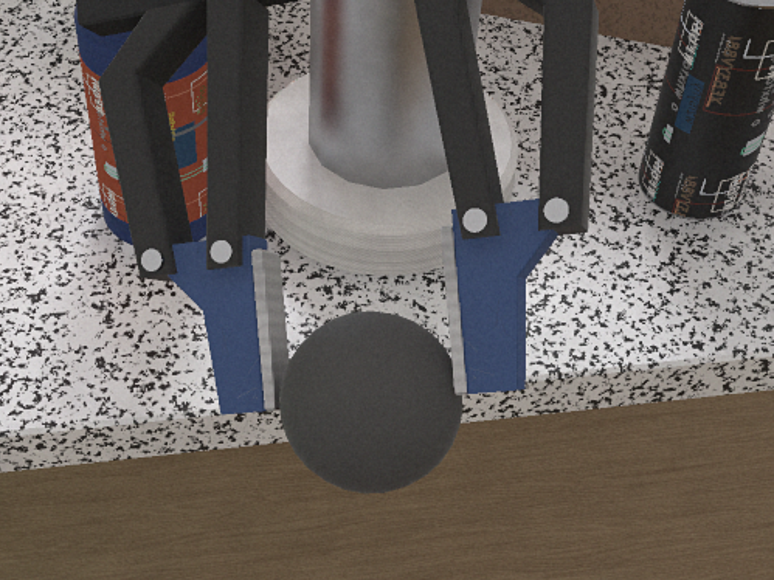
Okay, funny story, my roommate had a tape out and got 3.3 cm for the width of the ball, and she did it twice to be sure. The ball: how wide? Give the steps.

Actual span = 3.3 cm (from the question)
Answer: 3.3 cm
